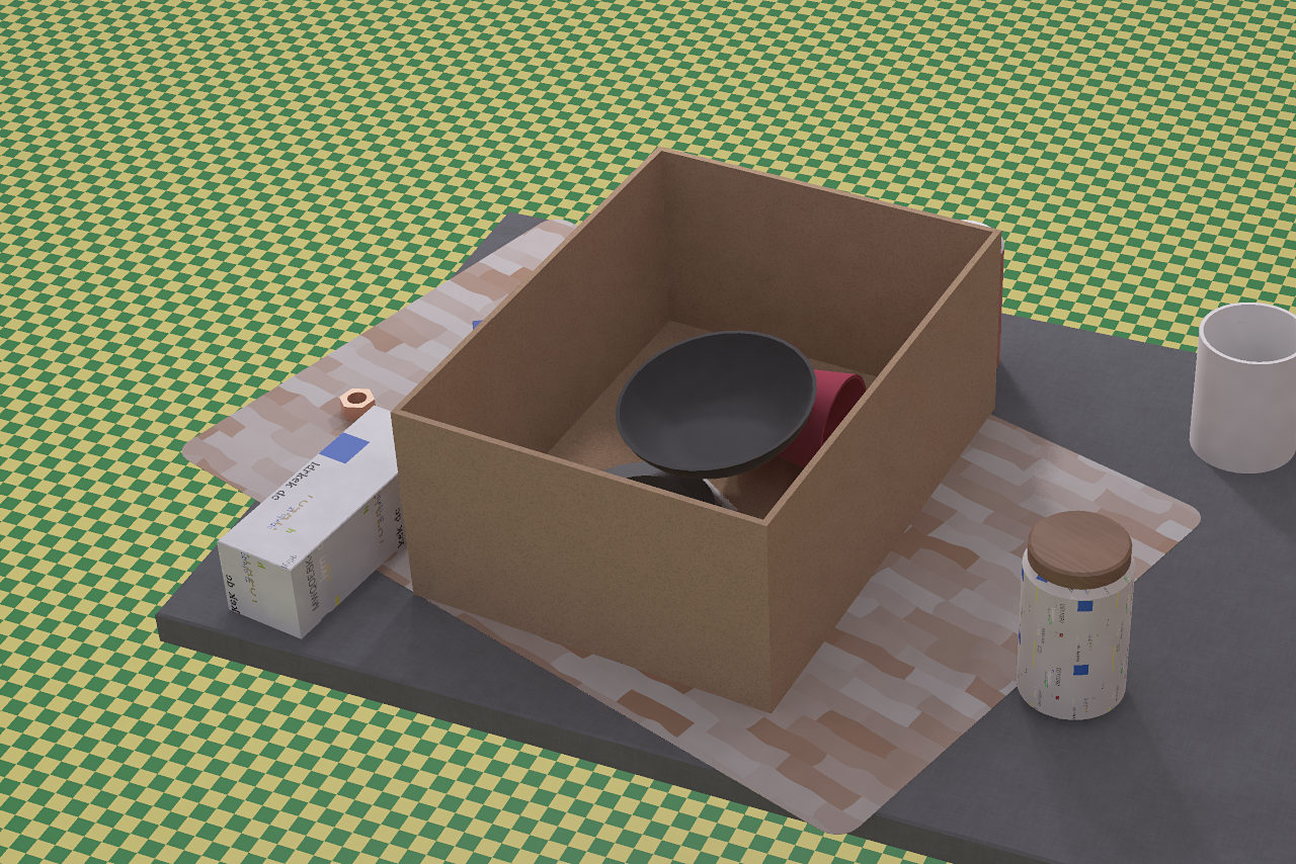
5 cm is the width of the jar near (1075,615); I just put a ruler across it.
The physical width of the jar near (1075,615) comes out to 5 cm.
